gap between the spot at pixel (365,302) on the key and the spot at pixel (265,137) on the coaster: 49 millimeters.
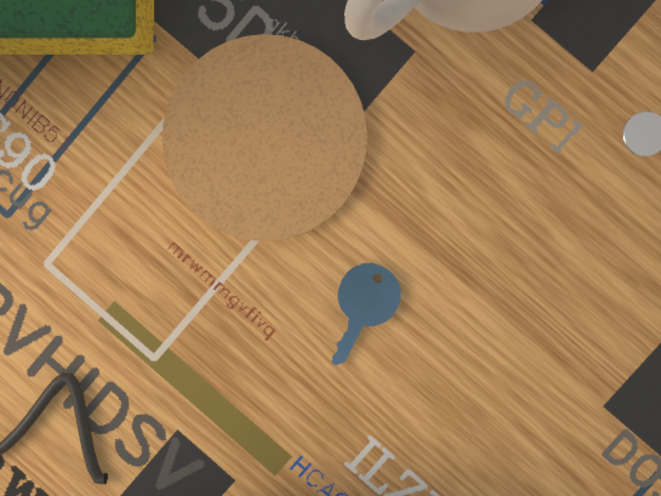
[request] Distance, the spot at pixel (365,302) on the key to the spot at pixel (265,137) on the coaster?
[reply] 49 millimeters
